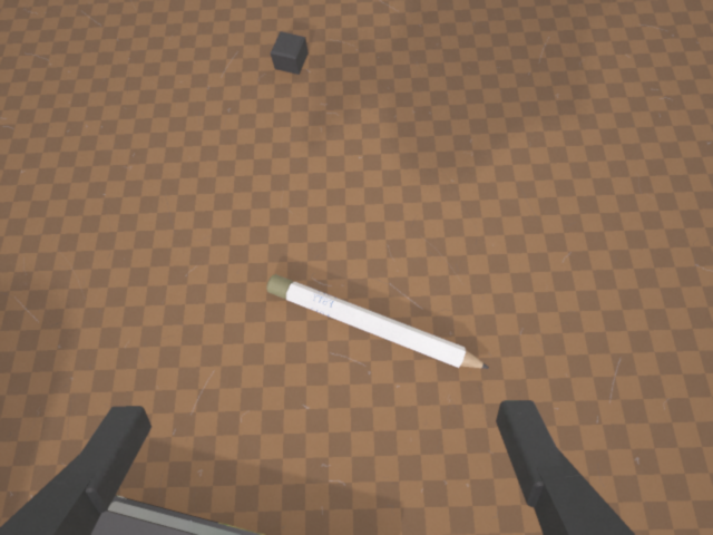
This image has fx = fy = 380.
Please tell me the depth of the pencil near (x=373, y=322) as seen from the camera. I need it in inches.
7.3 in
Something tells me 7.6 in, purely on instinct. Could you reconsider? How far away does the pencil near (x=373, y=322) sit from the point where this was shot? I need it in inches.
7.3 in
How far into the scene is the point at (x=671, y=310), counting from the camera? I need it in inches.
7.6 in
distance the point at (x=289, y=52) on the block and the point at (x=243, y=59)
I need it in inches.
1.5 in
